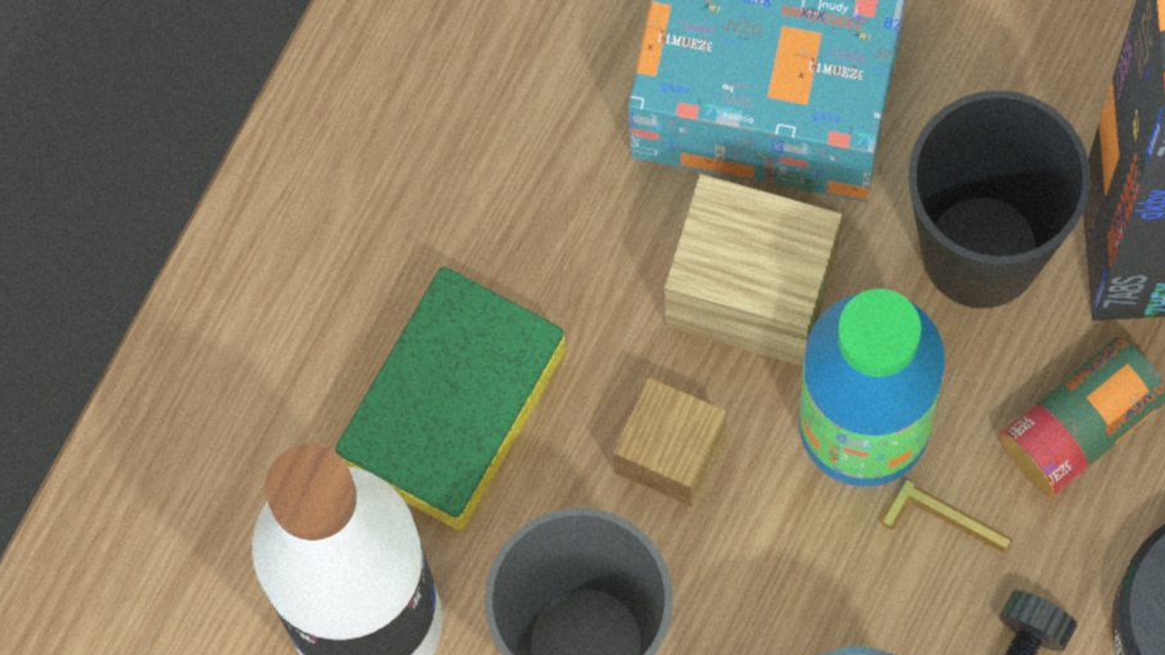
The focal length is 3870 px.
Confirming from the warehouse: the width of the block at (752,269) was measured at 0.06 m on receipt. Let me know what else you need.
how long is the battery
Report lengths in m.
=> 0.06 m
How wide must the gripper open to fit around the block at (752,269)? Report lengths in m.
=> 0.06 m
